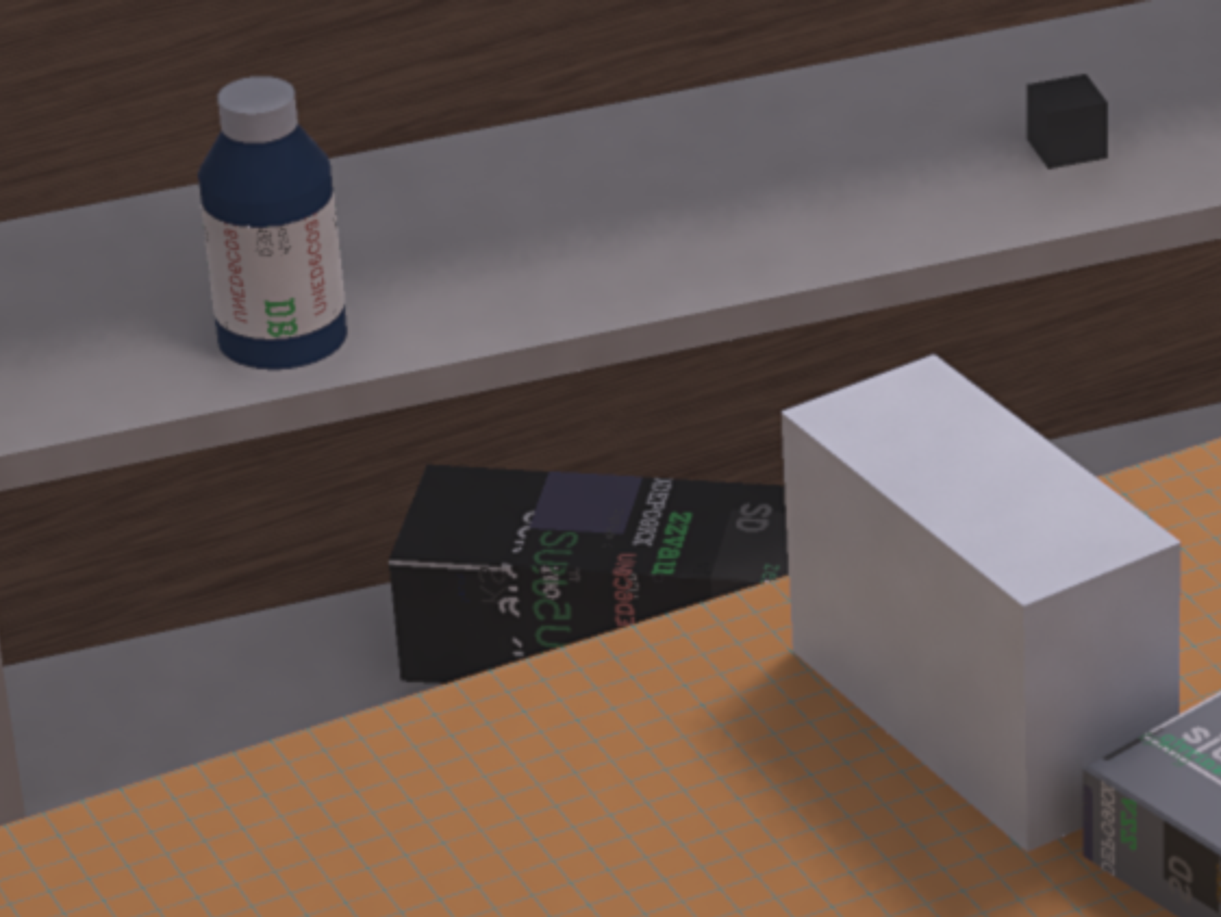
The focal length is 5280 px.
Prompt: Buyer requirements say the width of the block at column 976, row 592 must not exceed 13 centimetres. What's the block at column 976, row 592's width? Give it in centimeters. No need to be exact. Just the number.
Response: 10

